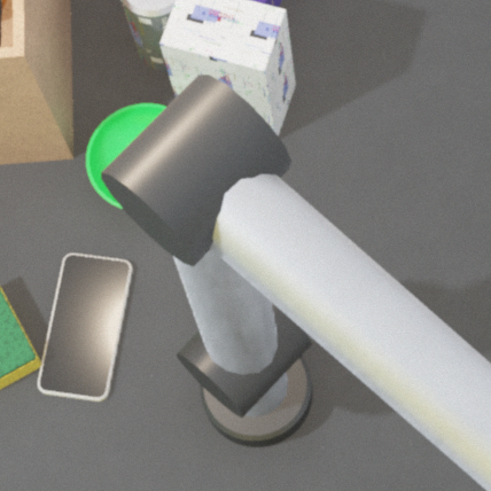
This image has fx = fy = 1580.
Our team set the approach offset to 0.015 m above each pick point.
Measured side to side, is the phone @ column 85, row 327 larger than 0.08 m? No.
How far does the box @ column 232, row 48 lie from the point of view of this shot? Approximately 1.41 m.
